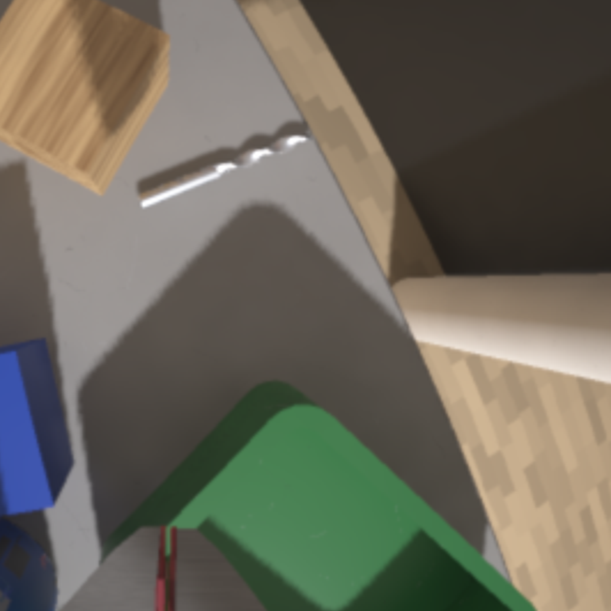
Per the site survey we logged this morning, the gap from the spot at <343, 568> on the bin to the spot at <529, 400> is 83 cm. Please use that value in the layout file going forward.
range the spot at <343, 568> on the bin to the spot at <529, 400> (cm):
83
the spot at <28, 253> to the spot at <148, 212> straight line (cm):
5
